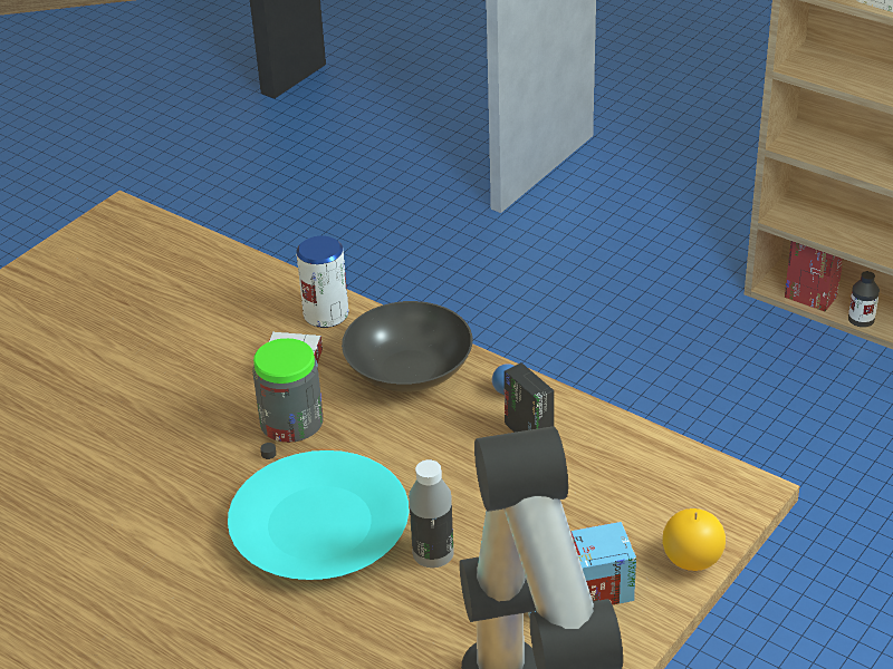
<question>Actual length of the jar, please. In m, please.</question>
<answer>0.14 m</answer>
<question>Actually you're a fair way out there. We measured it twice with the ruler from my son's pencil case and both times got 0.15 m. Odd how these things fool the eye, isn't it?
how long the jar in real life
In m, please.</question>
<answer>0.15 m</answer>
